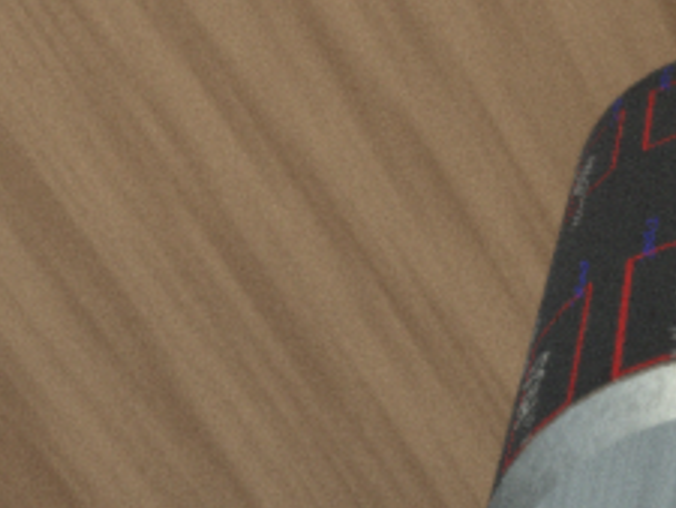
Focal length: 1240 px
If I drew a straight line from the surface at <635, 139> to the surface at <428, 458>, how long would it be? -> Somewhere around 113 mm.
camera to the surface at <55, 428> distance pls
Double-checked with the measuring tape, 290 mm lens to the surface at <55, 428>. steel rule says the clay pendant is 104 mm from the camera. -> I'll go with the given 290 mm.
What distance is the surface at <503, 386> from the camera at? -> It's 255 mm away.
